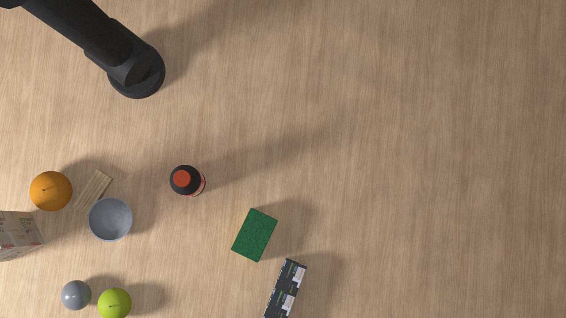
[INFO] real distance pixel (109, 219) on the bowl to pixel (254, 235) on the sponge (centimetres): 28.7
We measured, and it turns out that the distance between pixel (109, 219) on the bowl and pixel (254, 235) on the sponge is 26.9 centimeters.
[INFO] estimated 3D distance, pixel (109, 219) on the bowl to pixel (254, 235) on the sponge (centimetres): 26.9
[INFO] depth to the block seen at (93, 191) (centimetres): 117.1
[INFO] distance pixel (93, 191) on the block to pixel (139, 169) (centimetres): 9.2
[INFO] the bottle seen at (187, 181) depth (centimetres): 107
